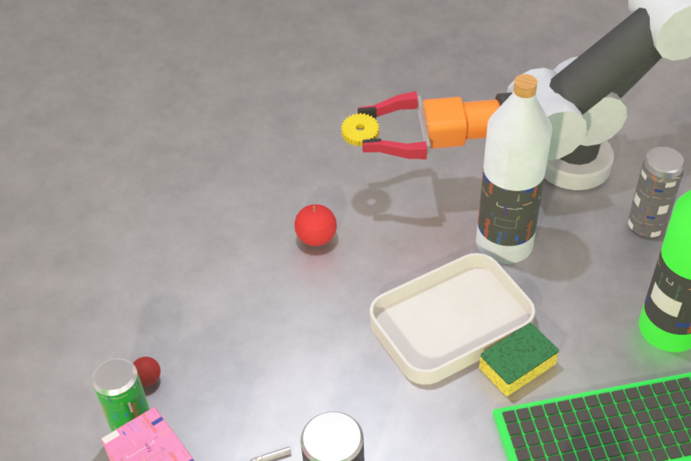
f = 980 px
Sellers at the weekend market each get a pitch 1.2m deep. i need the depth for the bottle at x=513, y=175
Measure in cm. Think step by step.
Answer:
True size ≈ 8.6 cm
Edge pixels: (484, 163), (545, 174)
Apparent size = sqrt((545 - 484)^2 + (174 - 163)^2) = 62 px
Depth = focal length * true size / apparent size = 980 * 8.6 / 62 = 135.9 cm
